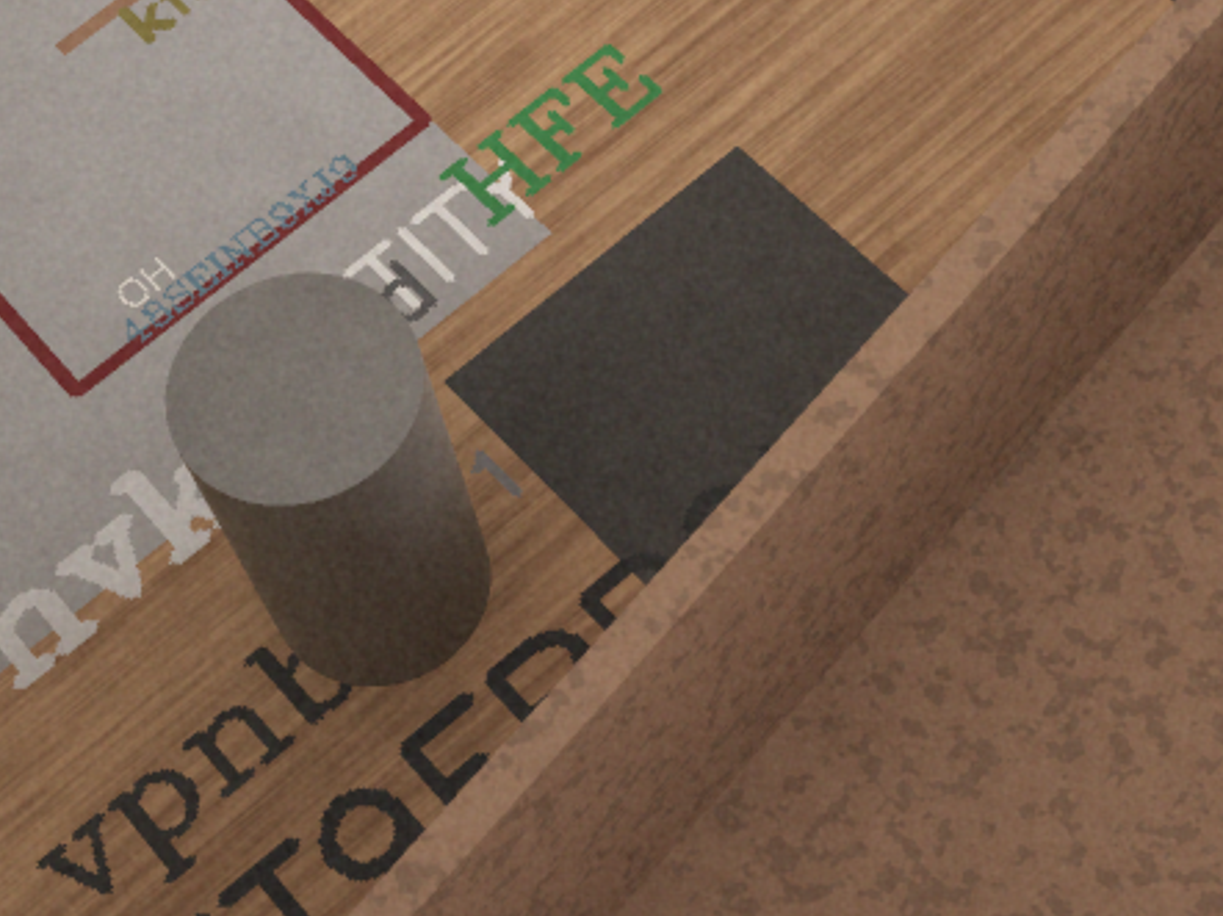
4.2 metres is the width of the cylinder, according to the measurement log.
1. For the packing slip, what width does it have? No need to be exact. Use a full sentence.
It looks closer to 0.03 metres, so I'd double-check that 4.2 metres.
